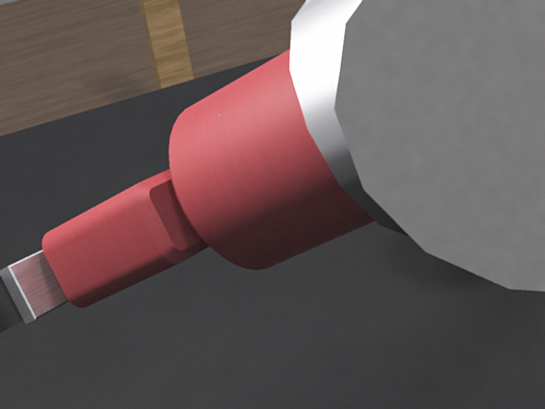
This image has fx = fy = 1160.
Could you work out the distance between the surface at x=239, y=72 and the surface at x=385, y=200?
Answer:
Around 65.5cm, point to point.
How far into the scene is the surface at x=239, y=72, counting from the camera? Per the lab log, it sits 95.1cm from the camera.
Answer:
It's 95.1cm away.
